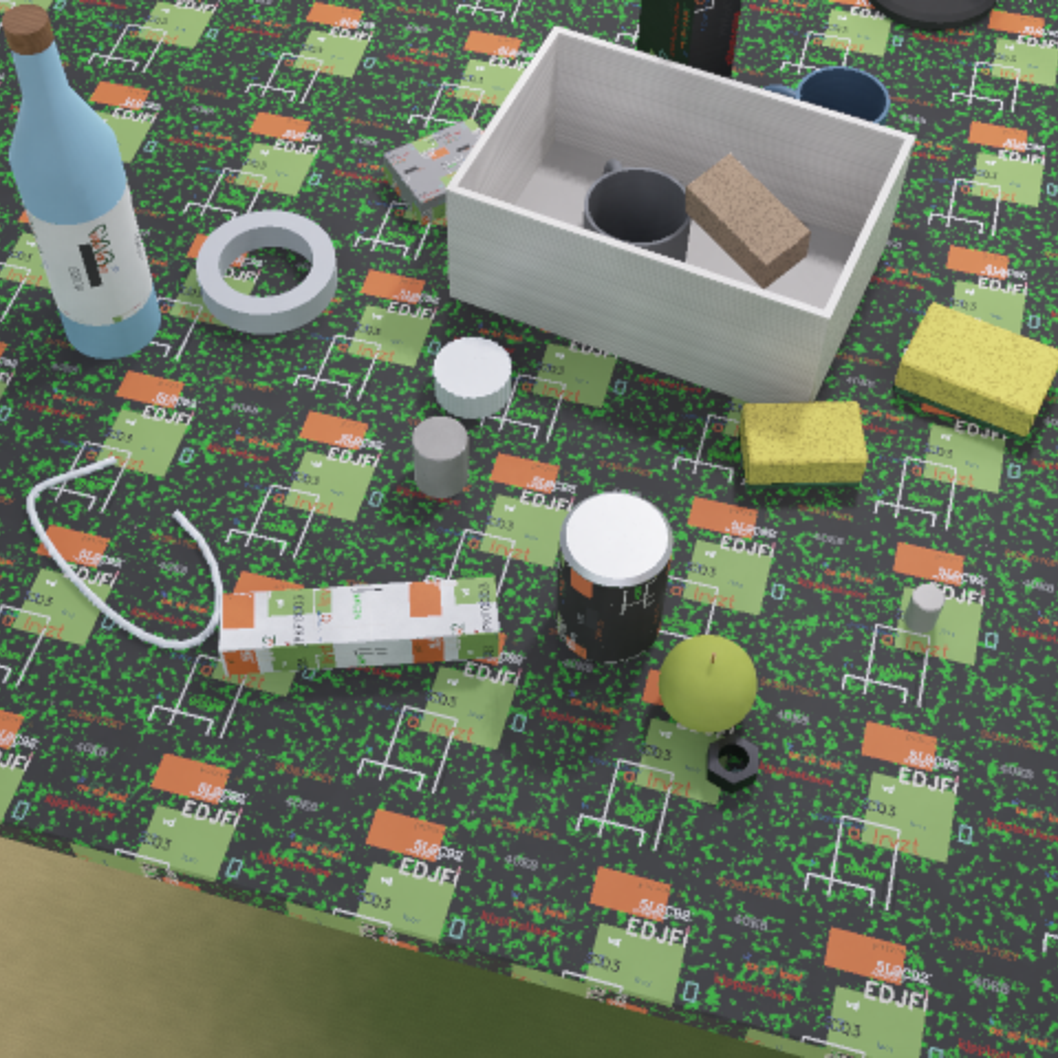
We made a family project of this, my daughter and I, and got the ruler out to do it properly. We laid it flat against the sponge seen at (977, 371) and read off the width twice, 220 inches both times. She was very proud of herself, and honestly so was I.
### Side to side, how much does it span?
220 inches can't be right. It looks like about 2.9 inches.

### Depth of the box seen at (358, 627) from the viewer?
45.3 inches

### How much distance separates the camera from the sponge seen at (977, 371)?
49.8 inches

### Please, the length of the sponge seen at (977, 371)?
4.1 inches

